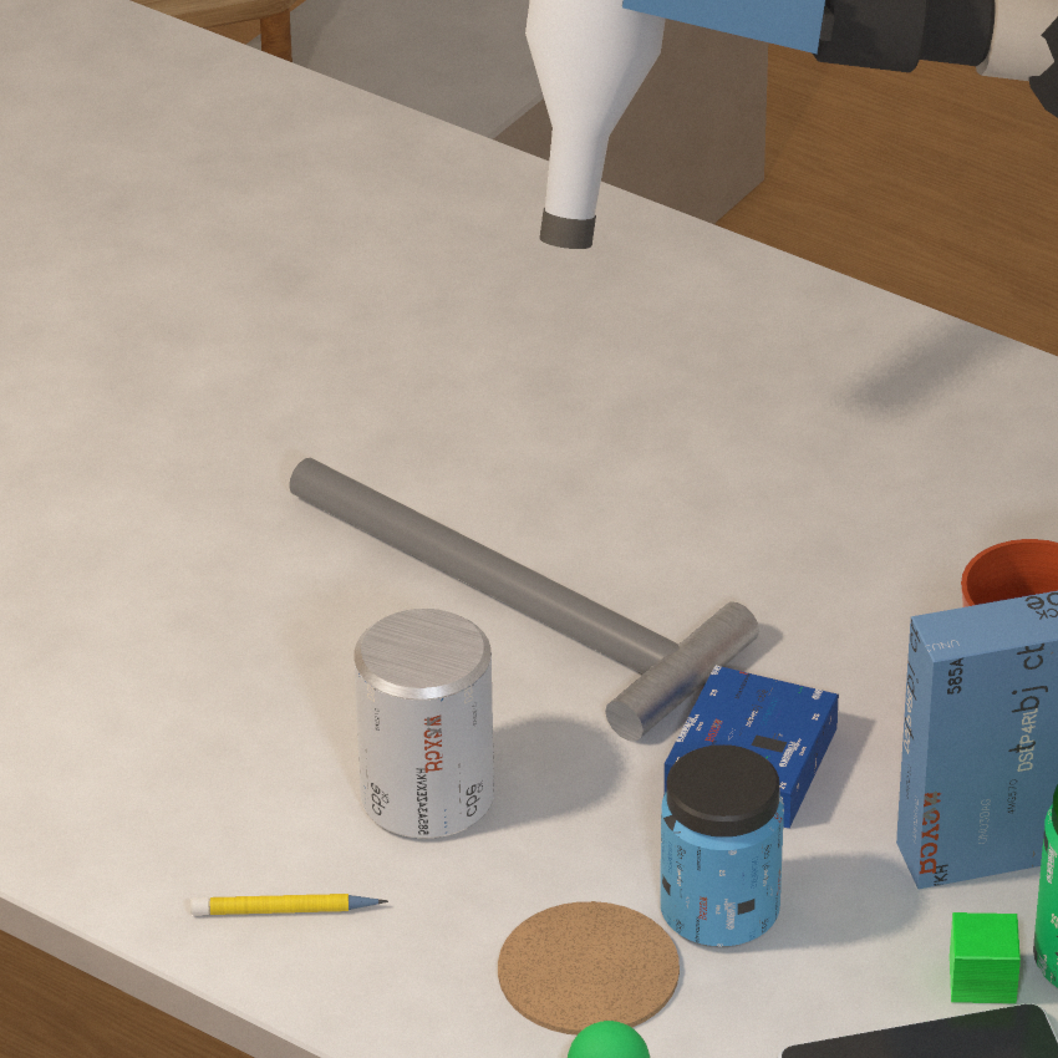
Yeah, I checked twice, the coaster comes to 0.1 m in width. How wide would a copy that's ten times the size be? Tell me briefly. It works out to 1 m.
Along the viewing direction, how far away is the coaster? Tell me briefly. The depth of the coaster is 2.32 m.
